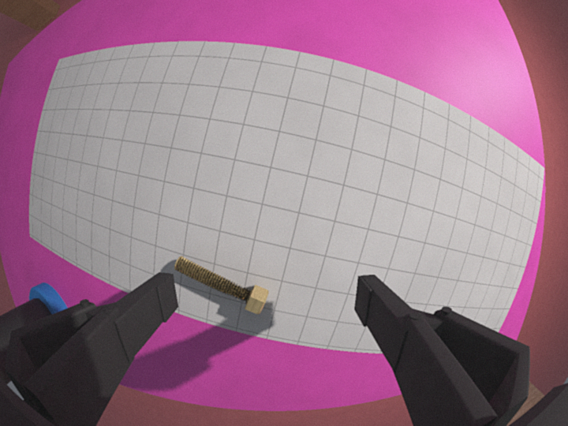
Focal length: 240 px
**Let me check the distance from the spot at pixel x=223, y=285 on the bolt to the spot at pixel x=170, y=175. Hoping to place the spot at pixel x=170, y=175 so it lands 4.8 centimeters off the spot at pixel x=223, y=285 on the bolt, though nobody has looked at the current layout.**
8.9 centimeters

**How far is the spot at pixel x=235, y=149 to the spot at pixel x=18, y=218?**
32.8 centimeters

